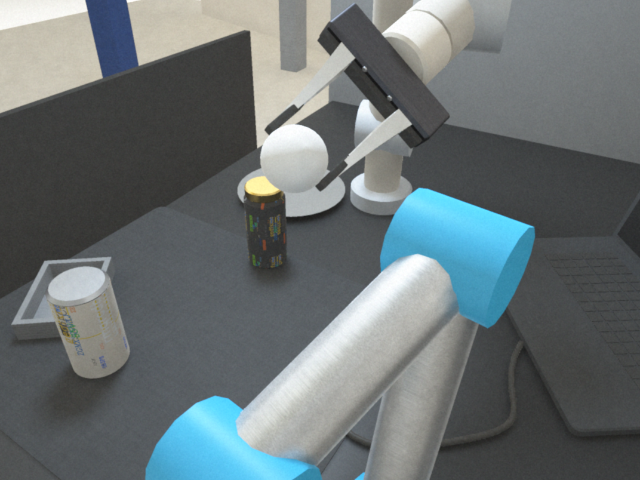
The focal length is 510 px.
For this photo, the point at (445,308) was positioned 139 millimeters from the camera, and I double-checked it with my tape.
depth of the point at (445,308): 139 millimeters
